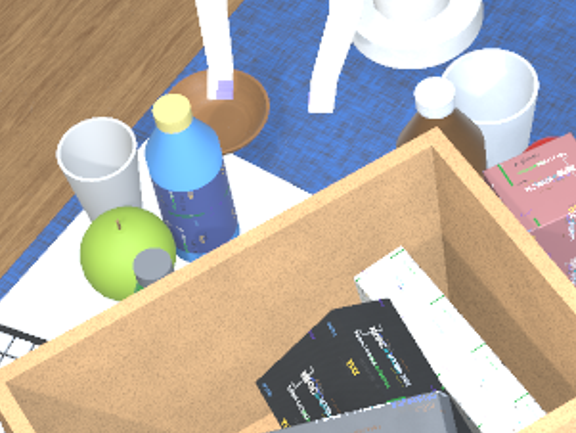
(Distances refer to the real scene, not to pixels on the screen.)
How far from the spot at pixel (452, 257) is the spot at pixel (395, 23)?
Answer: 0.3 metres.
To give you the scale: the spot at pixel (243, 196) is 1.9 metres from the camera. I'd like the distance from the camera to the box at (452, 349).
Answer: 1.58 metres.
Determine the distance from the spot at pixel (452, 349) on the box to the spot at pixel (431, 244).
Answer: 0.15 metres.
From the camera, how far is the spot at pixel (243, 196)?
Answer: 1.9 metres.
